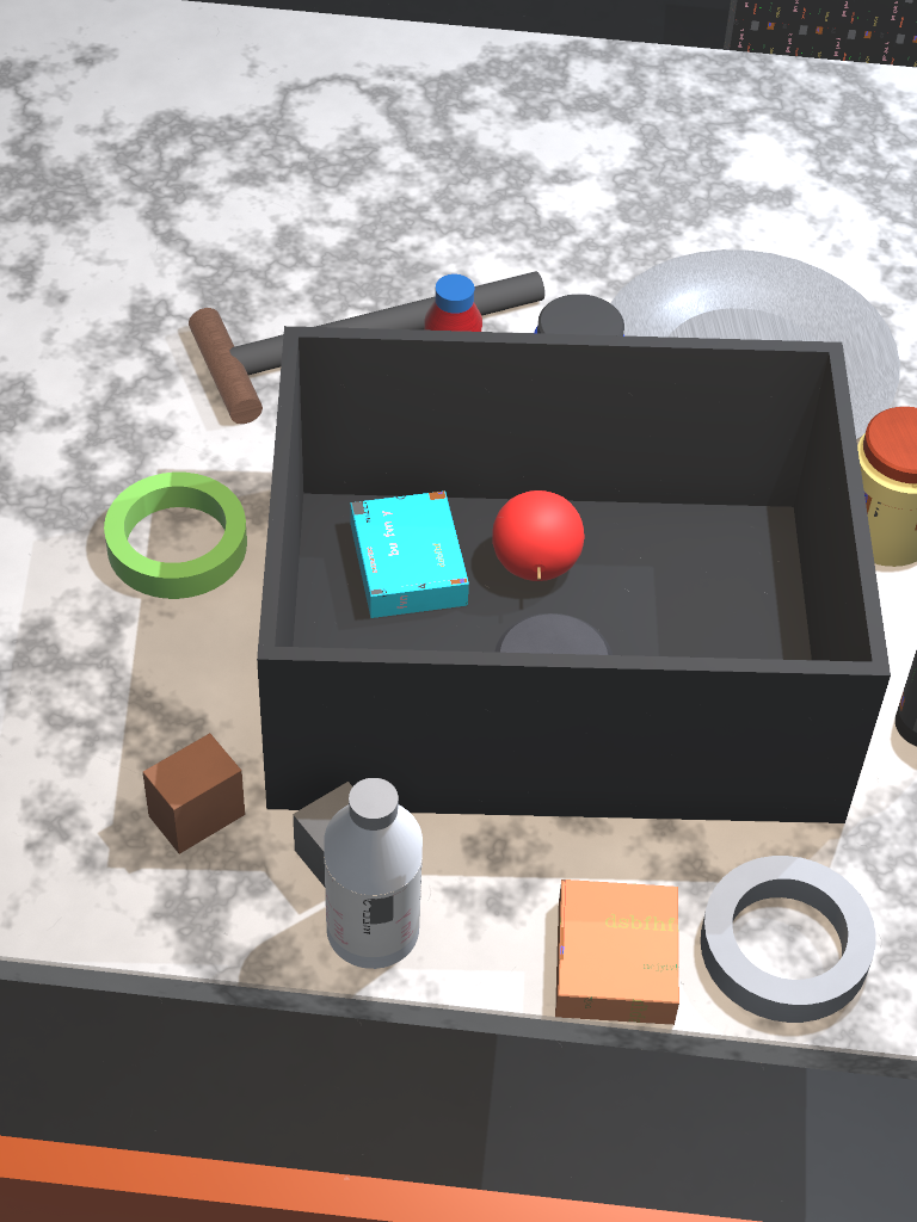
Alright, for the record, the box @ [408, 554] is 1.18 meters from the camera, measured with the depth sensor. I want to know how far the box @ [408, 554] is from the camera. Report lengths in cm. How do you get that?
Distance = 118.0 cm (as stated)
There's nothing to calculate: the depth is 118.0 cm.
